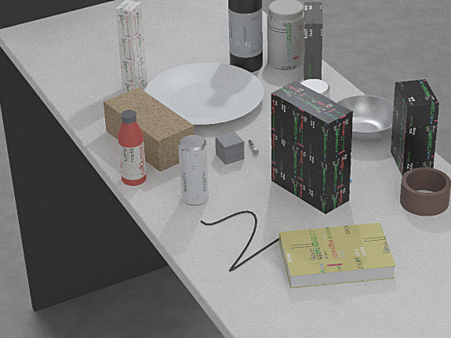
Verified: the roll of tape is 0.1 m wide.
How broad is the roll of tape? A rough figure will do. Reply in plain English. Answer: In reality, the roll of tape is 0.1 m wide.
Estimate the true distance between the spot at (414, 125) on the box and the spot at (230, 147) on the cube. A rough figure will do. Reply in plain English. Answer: The direct distance between the spot at (414, 125) on the box and the spot at (230, 147) on the cube works out to 0.4 m.
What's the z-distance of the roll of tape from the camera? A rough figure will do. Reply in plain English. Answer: The scene depth at the roll of tape is 2.5 m.
